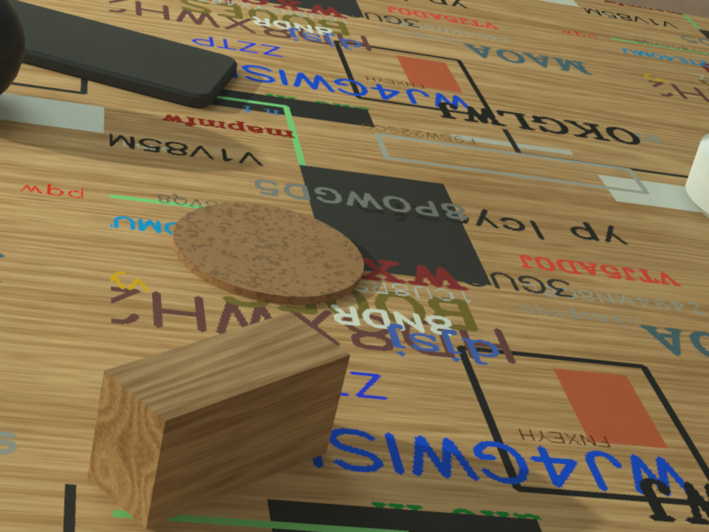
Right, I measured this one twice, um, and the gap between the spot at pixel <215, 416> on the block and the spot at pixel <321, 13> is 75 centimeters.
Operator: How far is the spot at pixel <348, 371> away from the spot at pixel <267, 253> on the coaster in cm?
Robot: About 12 centimeters.
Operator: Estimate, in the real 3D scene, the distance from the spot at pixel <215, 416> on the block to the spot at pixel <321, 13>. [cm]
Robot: 75 centimeters.
